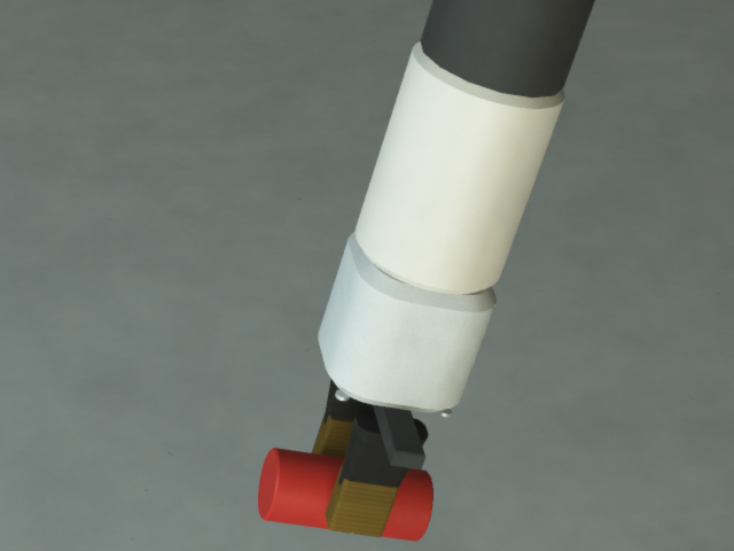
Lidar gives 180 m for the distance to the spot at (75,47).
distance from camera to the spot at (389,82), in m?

1.431 m.

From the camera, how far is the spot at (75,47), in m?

Roughly 1.453 m. The 180 m figure must have the wrong number or unit.

